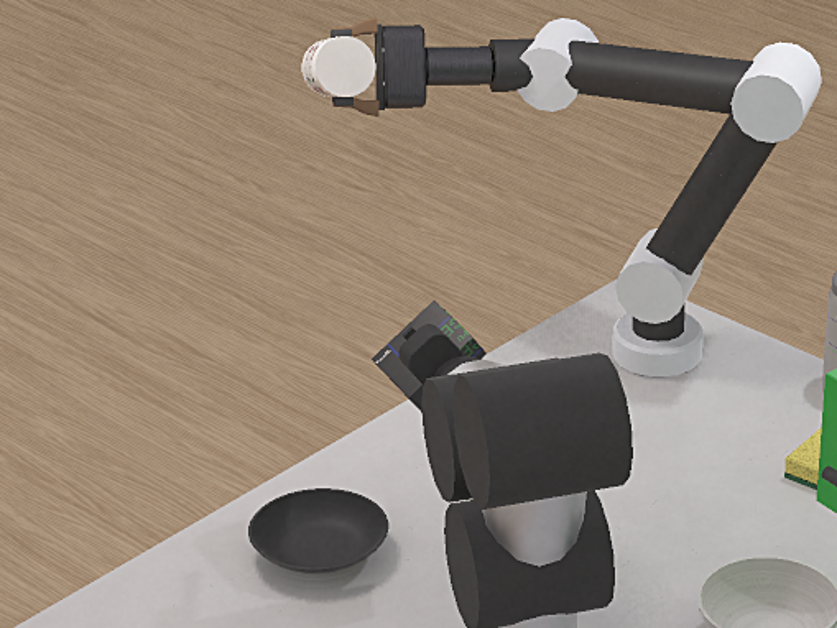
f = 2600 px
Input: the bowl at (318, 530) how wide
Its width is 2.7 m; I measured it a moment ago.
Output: I think there's been a mix-up: it looks like 0.13 m, not 2.7 m.
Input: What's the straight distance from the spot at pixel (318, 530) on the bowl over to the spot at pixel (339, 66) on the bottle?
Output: about 0.47 m
